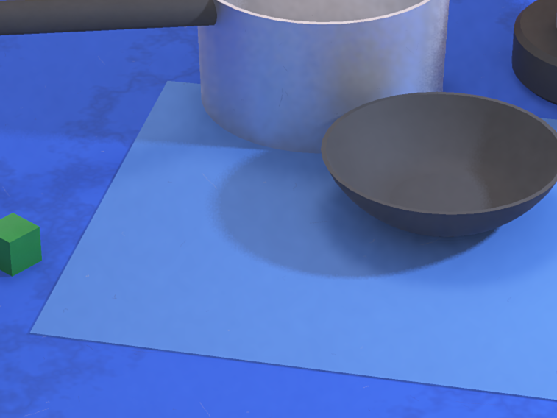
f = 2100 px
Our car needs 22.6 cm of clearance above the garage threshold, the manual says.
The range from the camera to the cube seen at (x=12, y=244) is 123.4 cm.
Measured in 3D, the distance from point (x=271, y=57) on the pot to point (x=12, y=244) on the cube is 21.8 cm.
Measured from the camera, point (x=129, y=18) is 132 cm away.
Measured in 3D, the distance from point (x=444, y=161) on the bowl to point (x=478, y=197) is 4.5 cm.
